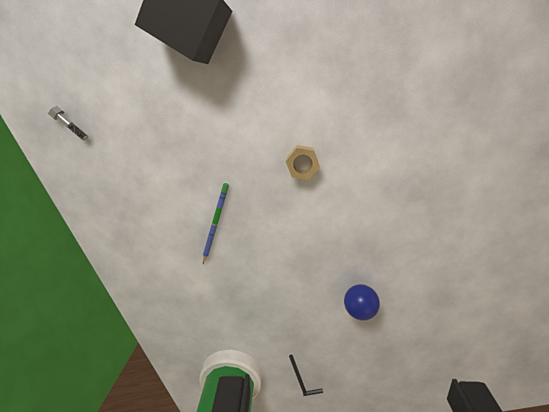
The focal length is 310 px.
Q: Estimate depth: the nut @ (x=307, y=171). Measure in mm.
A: 338
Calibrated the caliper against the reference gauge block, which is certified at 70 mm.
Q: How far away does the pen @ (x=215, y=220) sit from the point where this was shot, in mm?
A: 372
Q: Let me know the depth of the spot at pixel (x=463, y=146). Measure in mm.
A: 333
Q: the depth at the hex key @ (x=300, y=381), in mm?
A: 462
